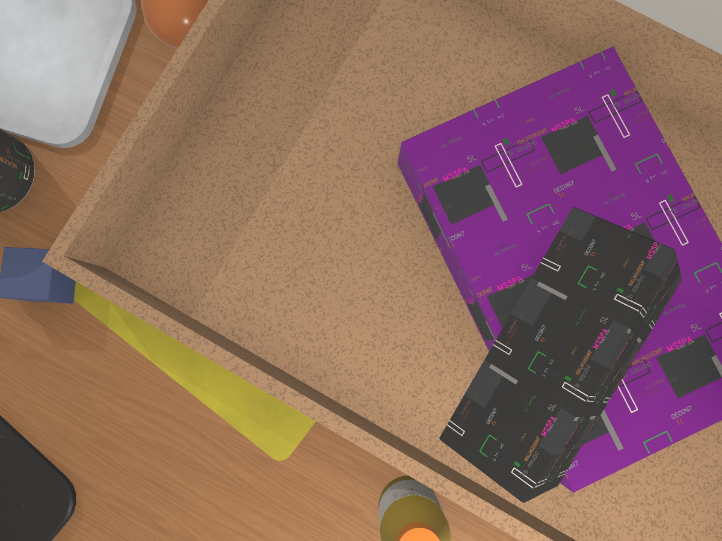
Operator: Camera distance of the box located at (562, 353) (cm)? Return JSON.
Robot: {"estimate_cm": 36}
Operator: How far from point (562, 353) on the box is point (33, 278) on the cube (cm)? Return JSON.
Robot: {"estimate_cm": 40.9}
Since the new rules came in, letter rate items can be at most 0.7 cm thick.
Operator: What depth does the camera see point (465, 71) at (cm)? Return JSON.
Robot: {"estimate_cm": 53.1}
